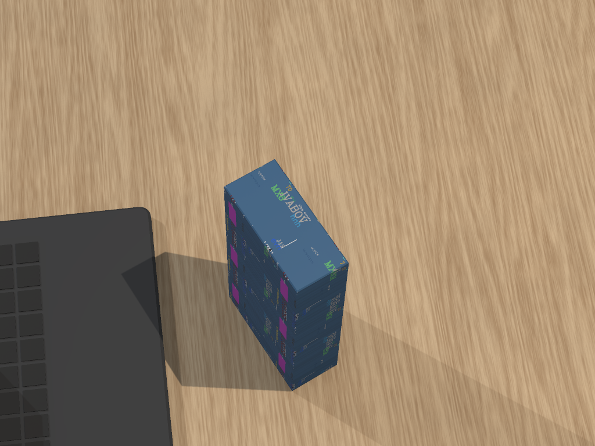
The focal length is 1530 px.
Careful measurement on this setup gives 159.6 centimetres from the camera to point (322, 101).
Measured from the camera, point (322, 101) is 159.6 centimetres away.
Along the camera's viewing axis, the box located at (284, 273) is 125.3 centimetres out.
